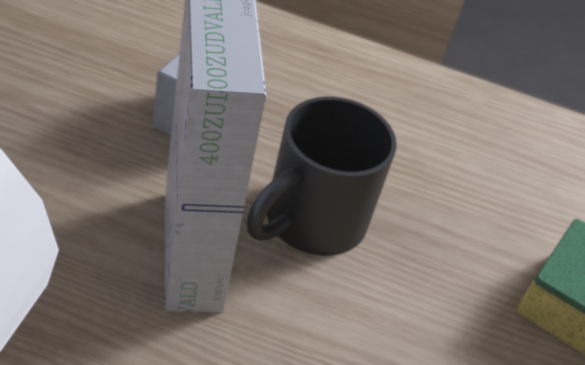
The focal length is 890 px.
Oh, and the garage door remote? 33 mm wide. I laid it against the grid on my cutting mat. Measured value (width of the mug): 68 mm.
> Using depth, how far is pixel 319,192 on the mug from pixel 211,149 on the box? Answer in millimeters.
120
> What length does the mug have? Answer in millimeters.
103
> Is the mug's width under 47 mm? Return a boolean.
False
